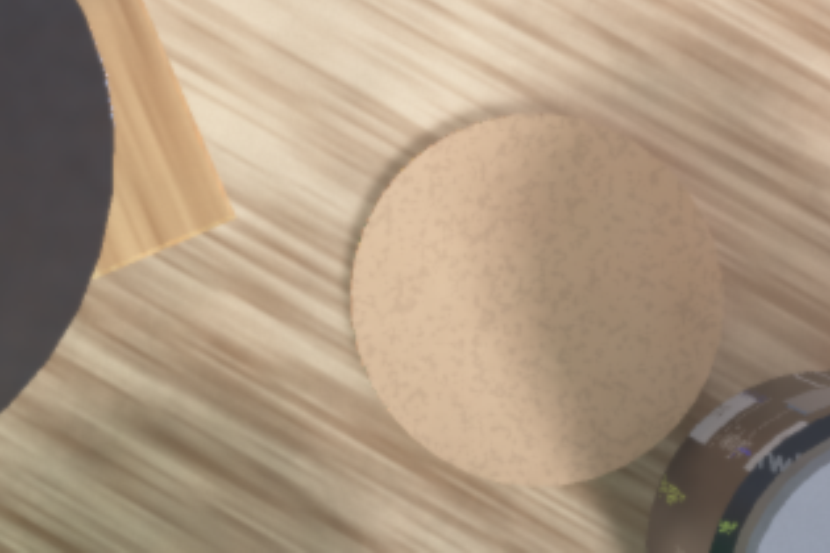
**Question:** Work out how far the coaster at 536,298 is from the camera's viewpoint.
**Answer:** 32.8 inches.

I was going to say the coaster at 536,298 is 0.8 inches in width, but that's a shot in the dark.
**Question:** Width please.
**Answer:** 3.5 inches.

